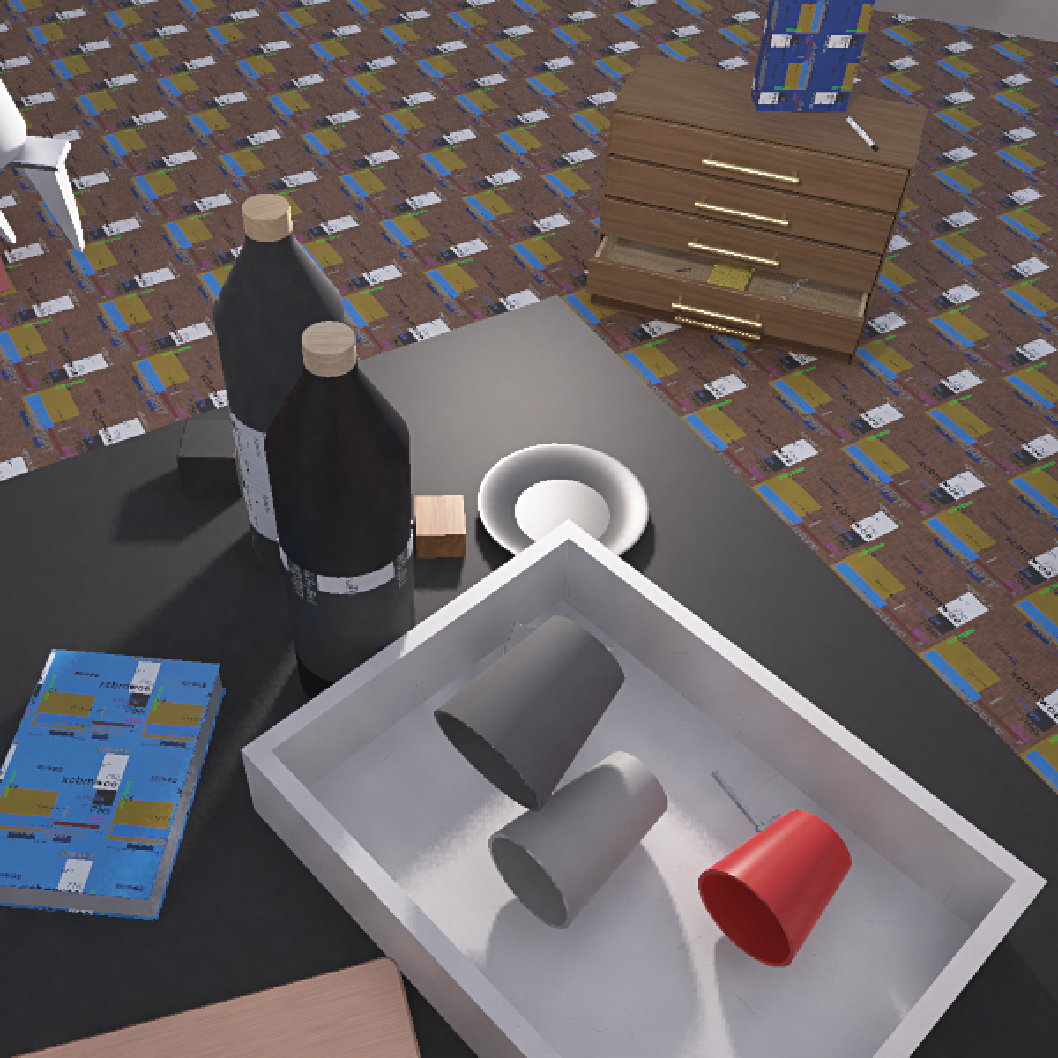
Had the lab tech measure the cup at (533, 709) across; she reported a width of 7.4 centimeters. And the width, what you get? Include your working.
True size: about 7.4 cm, as given
There's nothing to calculate: the width is 7.4 cm.
